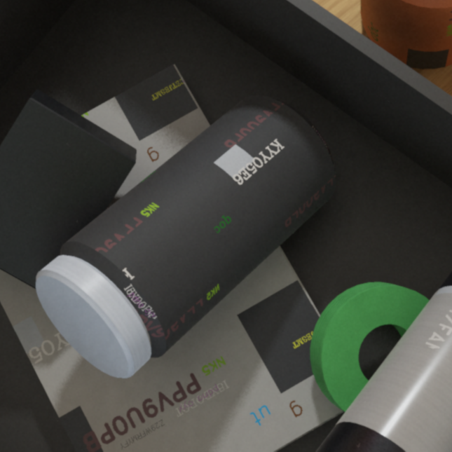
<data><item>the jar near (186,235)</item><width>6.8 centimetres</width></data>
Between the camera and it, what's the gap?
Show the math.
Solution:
True size = 6.8 cm (as stated)
Edges: (142, 181), (238, 284)
Apparent size = √((238 − 142)² + (284 − 181)²) = 141 px
Focal length ≈ 1090 px
Distance from the camera = focal length × true size ÷ apparent size = 1090 × 6.8 ÷ 141 = 52.6 cm
